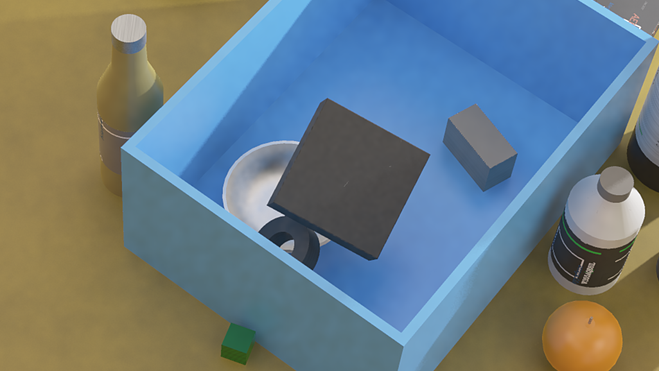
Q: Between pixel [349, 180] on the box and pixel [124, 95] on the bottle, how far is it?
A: 0.21 metres
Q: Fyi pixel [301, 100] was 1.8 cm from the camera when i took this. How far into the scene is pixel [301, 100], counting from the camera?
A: I think there's been a mix-up: it looks like 1.82 metres, not 1.8 cm.
